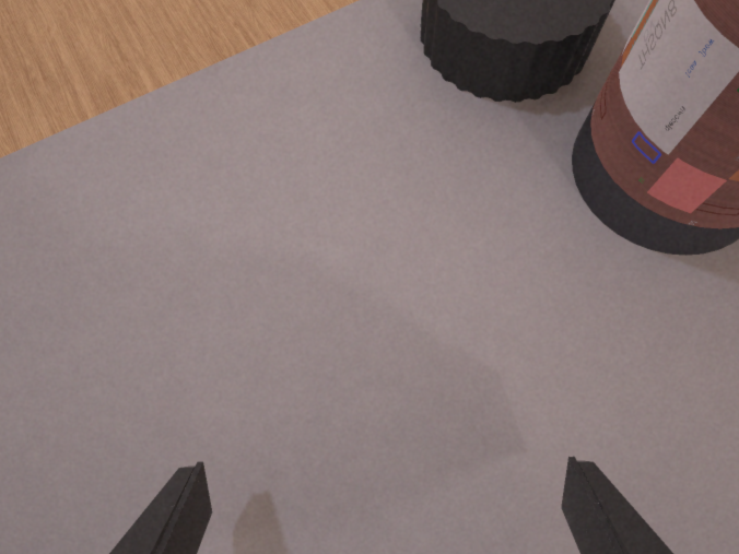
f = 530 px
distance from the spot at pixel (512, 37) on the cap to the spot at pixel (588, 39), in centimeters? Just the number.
2.3
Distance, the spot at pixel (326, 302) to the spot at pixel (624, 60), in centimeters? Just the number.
8.7
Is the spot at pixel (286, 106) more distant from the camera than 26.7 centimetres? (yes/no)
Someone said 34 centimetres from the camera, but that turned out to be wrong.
no
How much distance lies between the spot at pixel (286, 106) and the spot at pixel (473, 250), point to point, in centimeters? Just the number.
7
